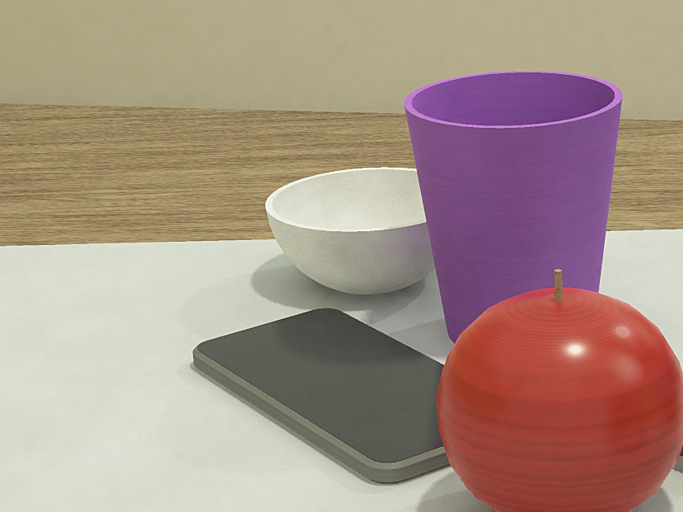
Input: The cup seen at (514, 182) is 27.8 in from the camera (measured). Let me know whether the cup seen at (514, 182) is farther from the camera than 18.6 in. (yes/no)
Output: Yes
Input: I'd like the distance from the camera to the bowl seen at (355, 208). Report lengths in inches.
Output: Depth: 34.2 in.
